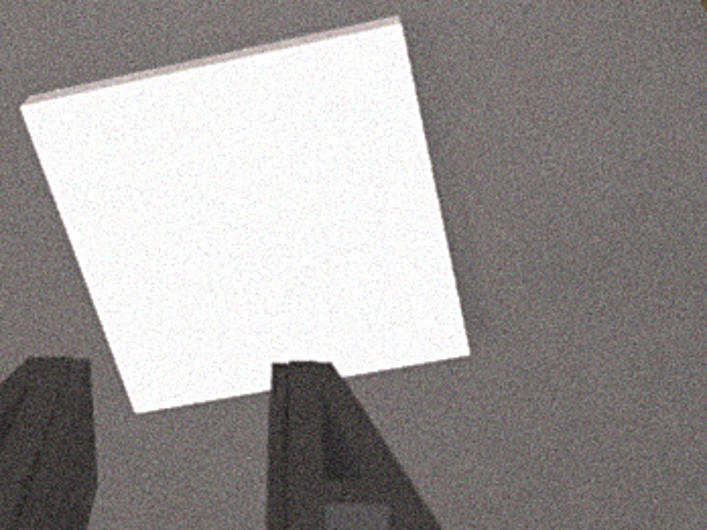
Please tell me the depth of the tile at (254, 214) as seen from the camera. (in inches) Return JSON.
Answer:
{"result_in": 6.3}
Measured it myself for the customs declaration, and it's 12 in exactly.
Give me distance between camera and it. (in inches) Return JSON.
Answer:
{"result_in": 12}
